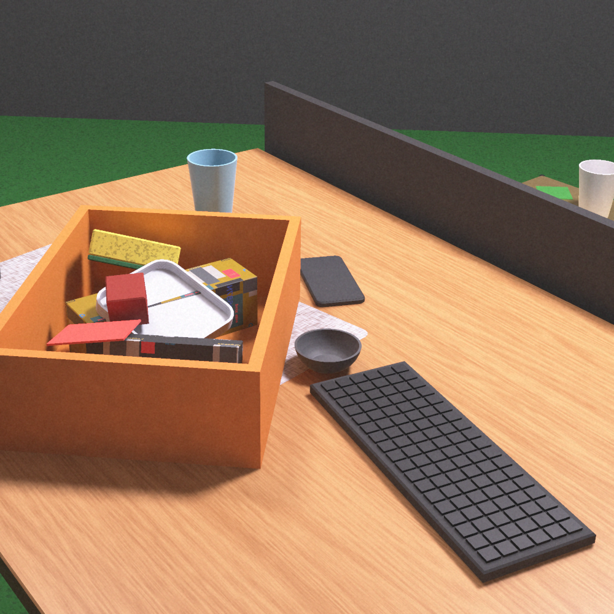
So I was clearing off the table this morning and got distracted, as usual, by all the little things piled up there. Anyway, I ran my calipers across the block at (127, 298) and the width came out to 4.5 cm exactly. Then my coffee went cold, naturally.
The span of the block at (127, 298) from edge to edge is 4.5 cm.
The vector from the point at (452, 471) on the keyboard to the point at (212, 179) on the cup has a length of 68.1 cm.
